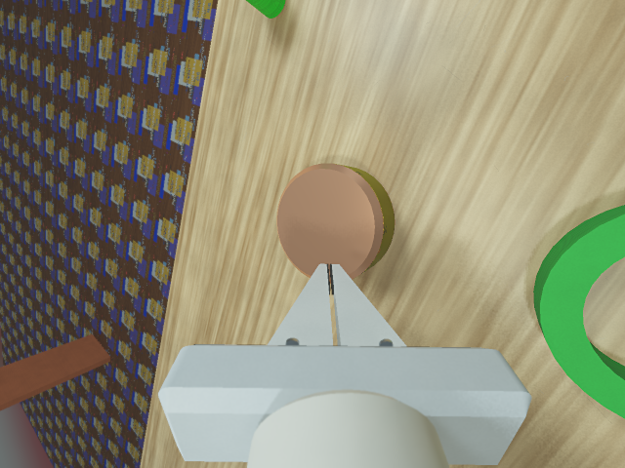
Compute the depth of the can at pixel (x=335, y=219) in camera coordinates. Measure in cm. Approx. 18.9 centimetres
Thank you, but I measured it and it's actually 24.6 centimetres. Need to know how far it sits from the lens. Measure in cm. 24.6 centimetres
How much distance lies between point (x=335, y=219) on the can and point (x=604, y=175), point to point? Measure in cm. Approx. 18.6 centimetres
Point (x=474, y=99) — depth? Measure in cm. Approx. 22.1 centimetres
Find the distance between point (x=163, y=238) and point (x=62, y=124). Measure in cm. Approx. 178.7 centimetres
